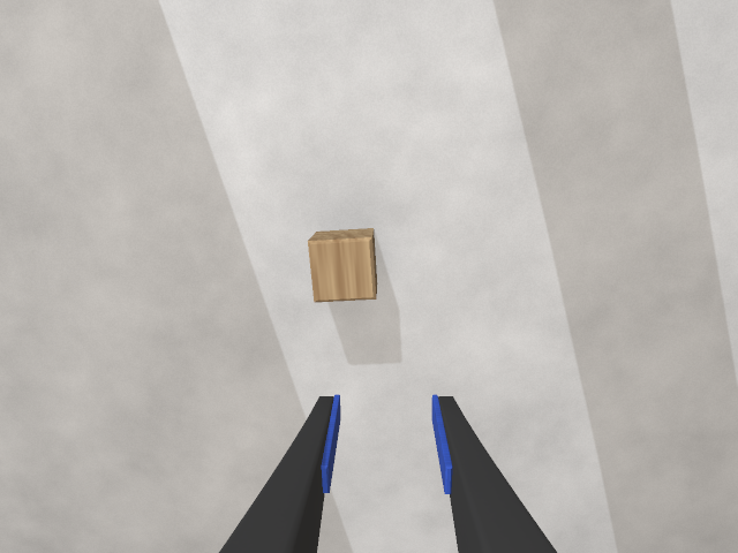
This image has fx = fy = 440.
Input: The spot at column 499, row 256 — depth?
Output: 23.1 cm.
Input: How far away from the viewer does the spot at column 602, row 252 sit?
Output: 22.9 cm.
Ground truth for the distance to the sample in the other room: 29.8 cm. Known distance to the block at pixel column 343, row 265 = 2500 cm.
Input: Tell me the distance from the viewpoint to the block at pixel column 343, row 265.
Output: That 2500 cm doesn't fit this picture. I'd estimate 20.4 cm.
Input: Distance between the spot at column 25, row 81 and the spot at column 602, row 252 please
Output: 30.5 cm.
